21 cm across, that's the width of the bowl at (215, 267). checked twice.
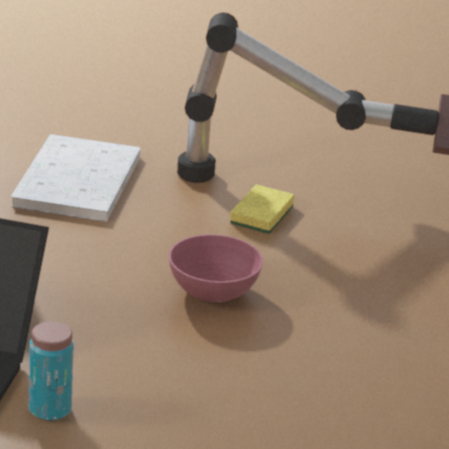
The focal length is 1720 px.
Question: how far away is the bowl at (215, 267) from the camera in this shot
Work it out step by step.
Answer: Actual span = 21.0 cm (from the question)
Endpoints: (170, 268), (261, 268)
Span in pixels = 261 - 170 = 91 px
Depth = focal length * actual span / span in pixels = 1720 * 21.0 / 91 = 396.9 cm
